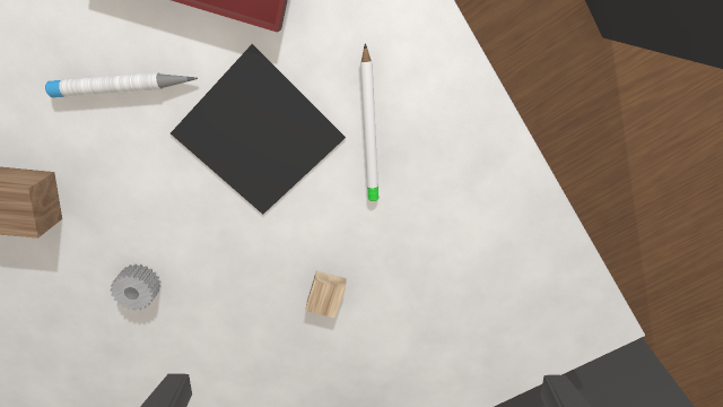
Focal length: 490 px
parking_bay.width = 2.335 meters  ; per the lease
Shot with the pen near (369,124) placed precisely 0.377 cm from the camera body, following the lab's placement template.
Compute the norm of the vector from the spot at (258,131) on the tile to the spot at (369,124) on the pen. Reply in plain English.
0.088 meters
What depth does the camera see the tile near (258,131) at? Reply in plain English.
Depth: 0.386 meters.
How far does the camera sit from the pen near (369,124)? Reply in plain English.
I think there's been a mix-up: it looks like 0.377 meters, not 0.377 cm.
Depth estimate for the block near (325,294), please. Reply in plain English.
Depth: 0.433 meters.
